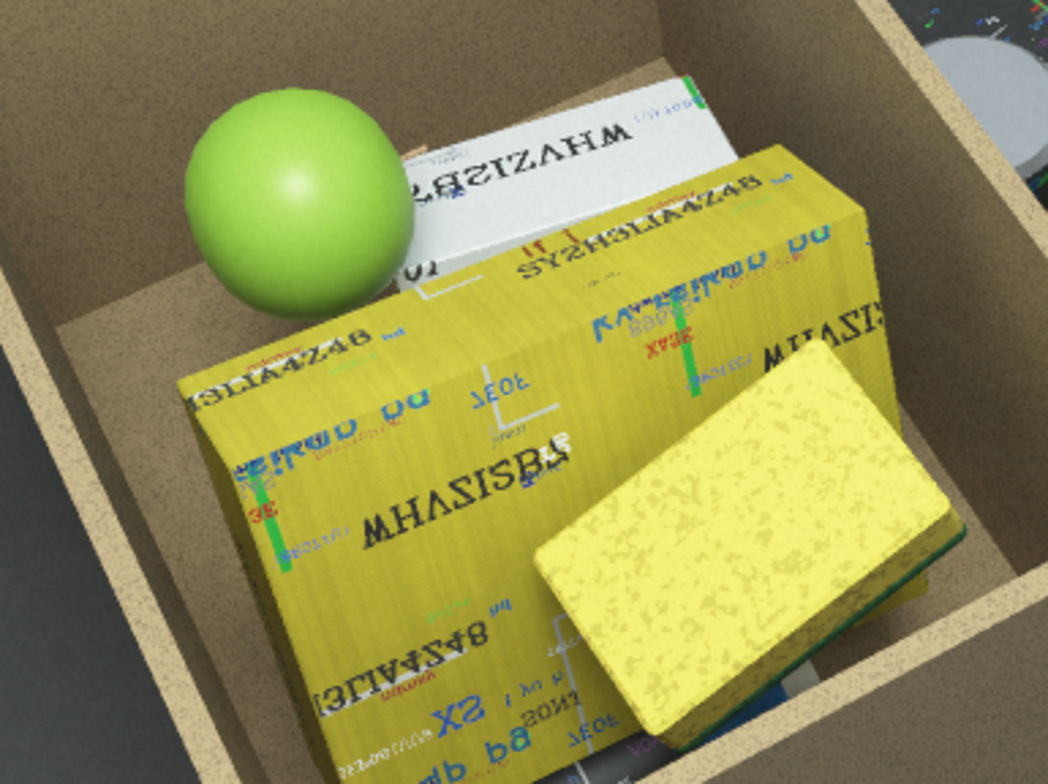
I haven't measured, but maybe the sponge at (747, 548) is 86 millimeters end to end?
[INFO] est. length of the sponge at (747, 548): 114 millimeters.
